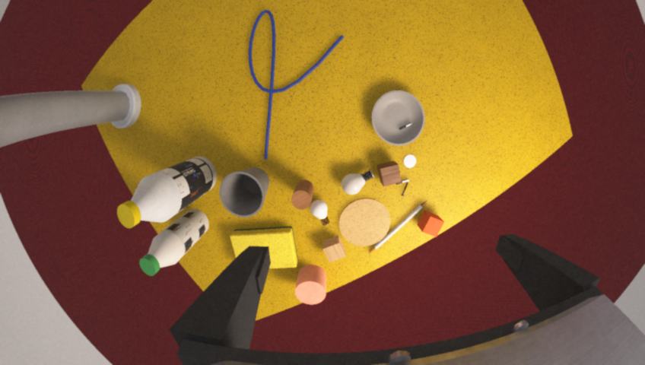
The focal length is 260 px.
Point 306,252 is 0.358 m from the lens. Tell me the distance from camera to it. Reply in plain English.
The z-distance from the camera to point 306,252 is 0.358 m.

